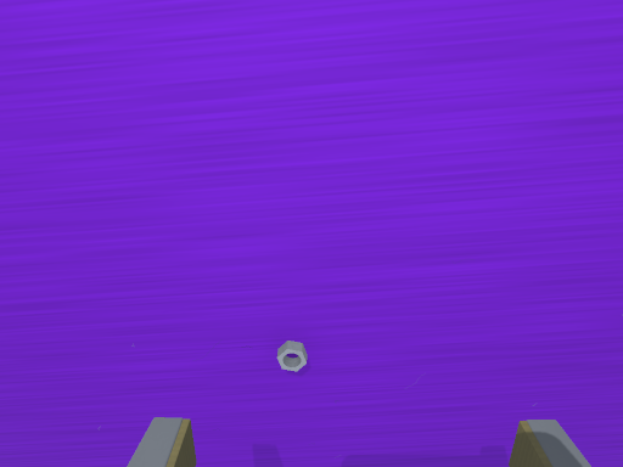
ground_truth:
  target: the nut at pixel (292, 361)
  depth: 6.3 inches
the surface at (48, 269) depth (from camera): 5.8 inches
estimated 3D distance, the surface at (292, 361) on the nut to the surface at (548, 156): 4.3 inches
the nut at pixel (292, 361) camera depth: 6.3 inches
